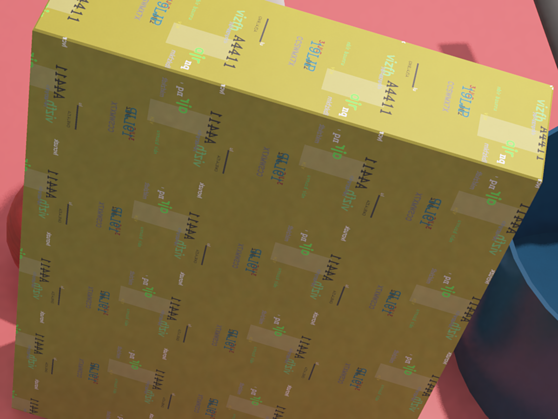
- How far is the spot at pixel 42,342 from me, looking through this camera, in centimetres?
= 67.6
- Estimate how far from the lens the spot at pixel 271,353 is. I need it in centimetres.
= 63.7
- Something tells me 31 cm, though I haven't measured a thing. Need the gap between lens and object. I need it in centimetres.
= 63.7
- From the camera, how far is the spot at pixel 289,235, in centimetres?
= 56.9
